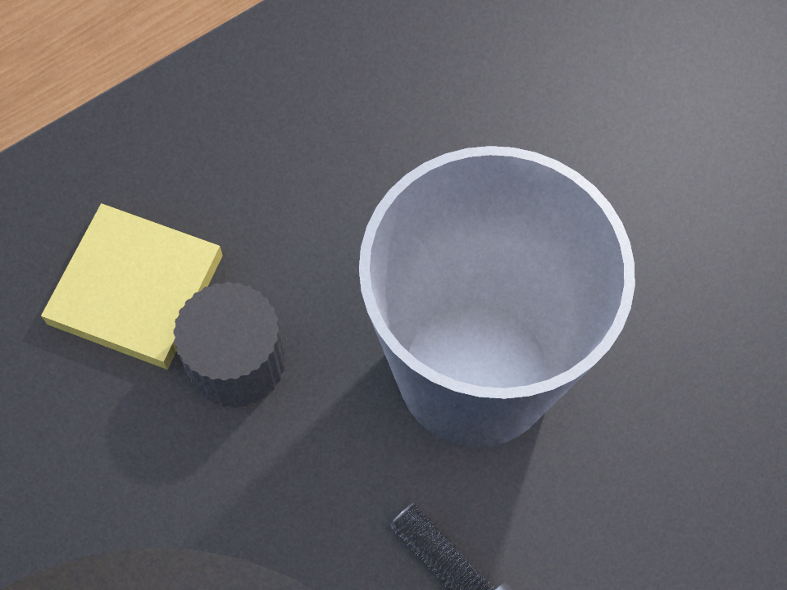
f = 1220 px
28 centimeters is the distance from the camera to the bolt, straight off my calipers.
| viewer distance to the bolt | 28 centimeters. |
